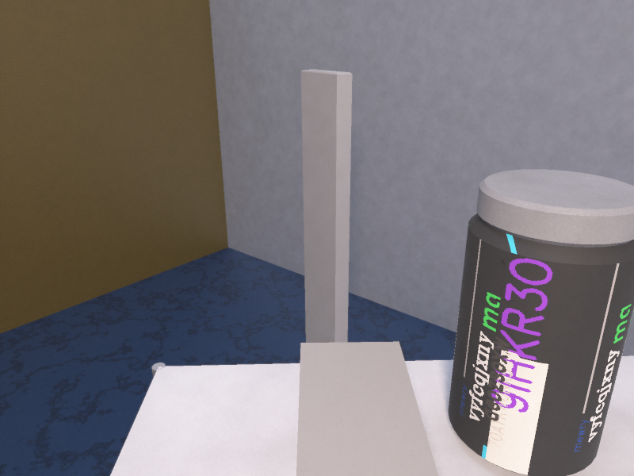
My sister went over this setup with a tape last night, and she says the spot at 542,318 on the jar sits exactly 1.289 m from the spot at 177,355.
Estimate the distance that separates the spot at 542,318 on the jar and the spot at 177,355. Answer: 1.289 m
